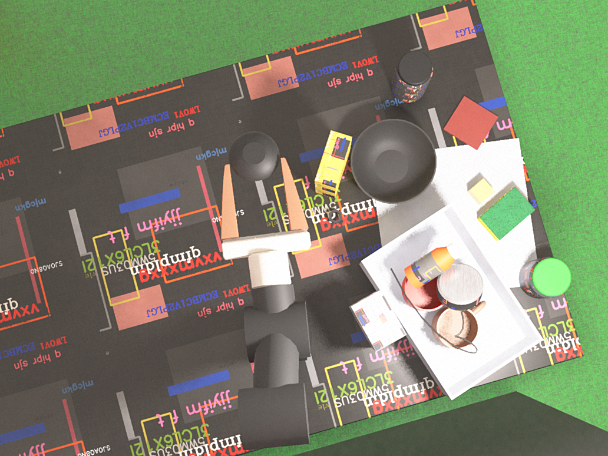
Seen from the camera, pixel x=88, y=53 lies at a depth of 280 centimeters.
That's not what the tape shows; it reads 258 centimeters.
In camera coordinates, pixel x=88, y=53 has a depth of 258 centimeters.
